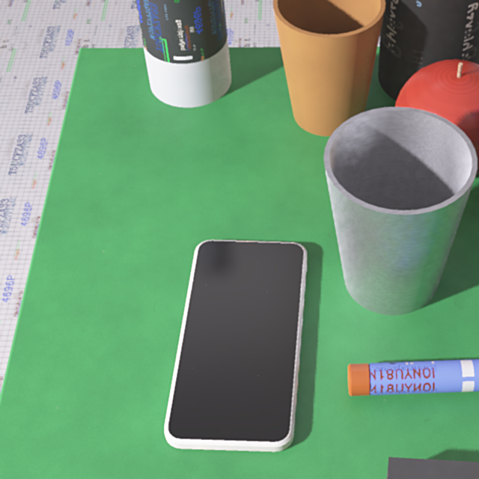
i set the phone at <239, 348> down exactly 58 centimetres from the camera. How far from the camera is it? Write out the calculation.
Distance from the camera = 58.0 cm (as stated)
No estimate is needed, so the answer is 58.0 cm.
